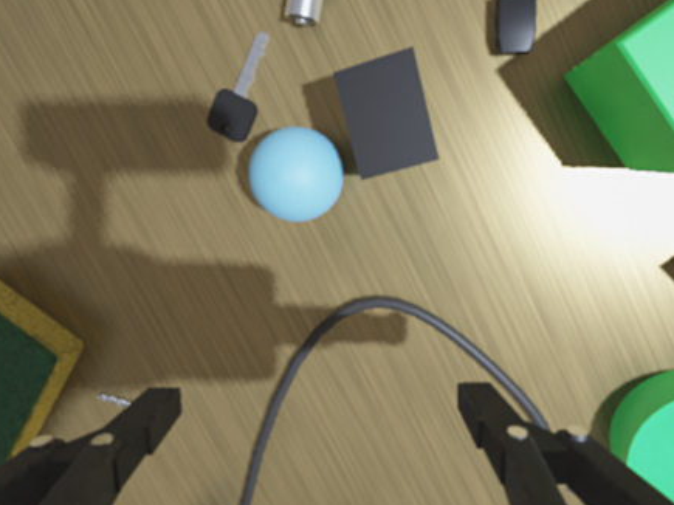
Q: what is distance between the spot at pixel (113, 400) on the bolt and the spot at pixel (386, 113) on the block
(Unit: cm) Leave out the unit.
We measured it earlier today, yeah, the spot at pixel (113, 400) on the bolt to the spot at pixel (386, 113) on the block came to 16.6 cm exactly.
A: 16.6
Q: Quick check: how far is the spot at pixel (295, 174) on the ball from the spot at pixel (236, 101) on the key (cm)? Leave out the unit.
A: 4.6
